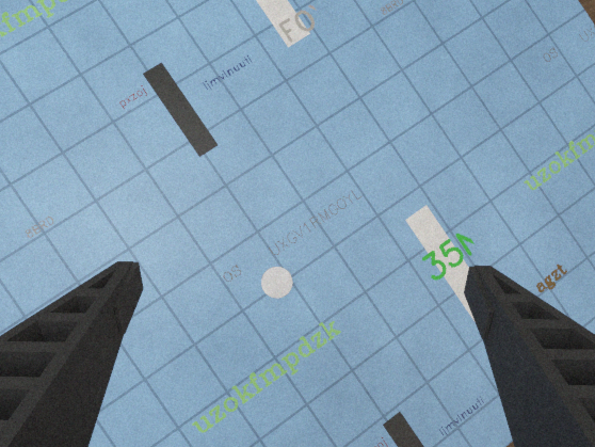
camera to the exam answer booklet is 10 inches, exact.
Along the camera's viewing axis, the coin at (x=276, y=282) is 12.4 inches out.
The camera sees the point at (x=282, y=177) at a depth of 12.7 inches.
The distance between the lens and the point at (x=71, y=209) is 12 inches.
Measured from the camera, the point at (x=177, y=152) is 12.4 inches away.
